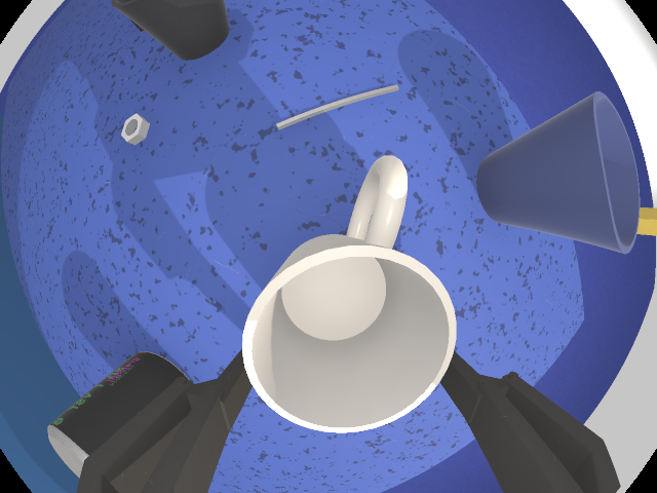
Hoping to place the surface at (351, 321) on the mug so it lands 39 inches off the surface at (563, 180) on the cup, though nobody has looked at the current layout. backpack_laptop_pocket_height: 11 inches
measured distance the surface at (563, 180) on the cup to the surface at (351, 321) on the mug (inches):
5
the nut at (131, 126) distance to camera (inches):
5
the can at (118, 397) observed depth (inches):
3
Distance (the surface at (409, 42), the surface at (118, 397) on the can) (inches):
12
